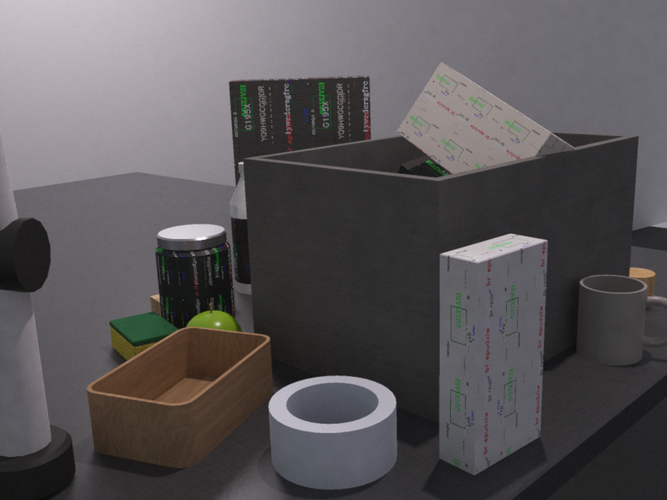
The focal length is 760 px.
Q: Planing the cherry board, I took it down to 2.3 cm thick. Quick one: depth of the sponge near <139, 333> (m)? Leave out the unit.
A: 0.836
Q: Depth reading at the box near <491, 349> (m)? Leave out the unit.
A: 0.579
